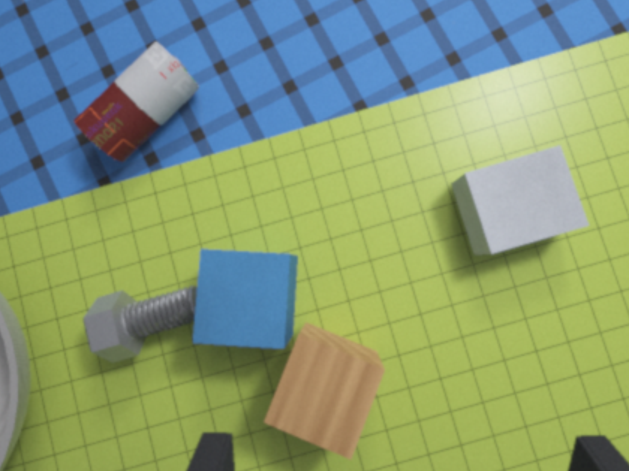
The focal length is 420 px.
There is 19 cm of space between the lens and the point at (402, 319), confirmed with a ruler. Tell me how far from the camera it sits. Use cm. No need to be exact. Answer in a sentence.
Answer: The depth is 19 cm.
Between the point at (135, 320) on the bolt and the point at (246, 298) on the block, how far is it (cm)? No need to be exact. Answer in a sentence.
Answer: It comes to 5 cm.
